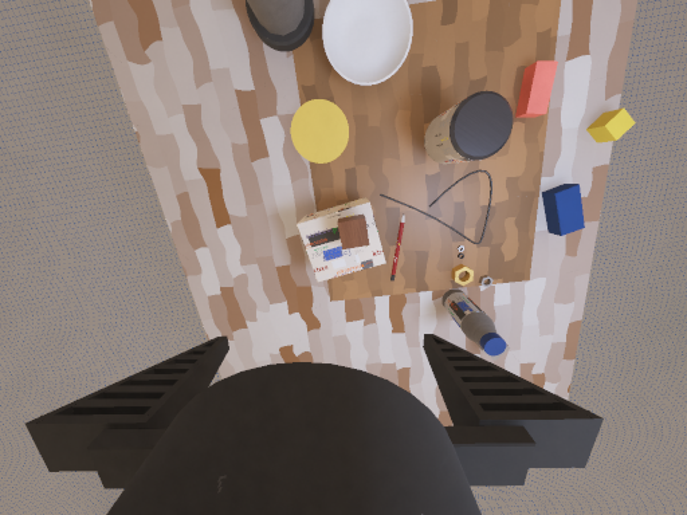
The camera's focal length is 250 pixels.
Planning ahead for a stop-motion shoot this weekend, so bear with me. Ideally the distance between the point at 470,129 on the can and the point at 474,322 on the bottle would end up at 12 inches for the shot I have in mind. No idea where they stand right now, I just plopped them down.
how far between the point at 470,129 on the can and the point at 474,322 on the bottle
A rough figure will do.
11 inches

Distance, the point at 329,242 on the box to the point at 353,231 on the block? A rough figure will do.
2 inches

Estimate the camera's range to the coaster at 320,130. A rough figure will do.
16 inches

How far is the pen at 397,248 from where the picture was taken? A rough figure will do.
18 inches

